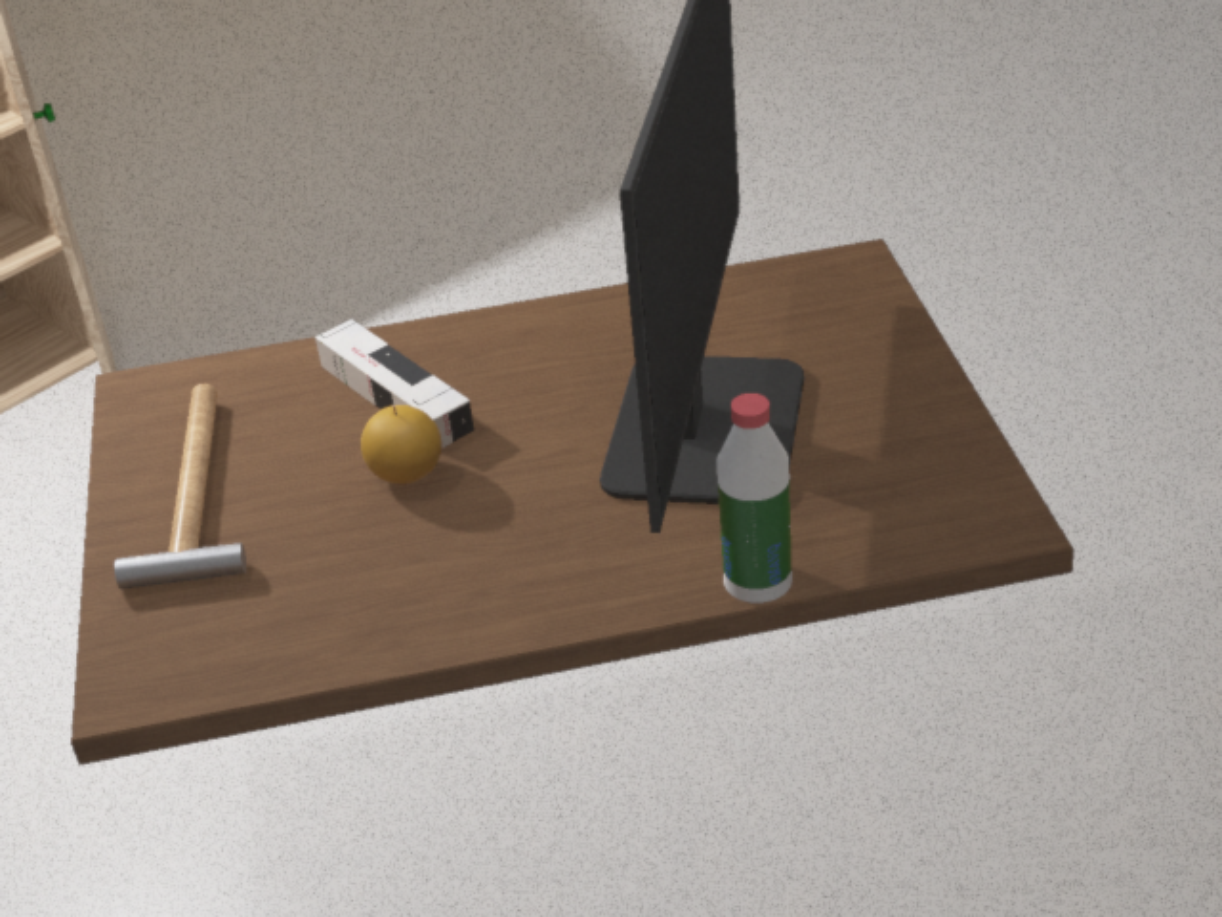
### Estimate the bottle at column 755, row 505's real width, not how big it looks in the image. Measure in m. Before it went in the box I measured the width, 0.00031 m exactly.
That 0.00031 m doesn't fit this picture. I'd estimate 0.06 m.

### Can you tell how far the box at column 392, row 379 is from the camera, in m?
1.75 m

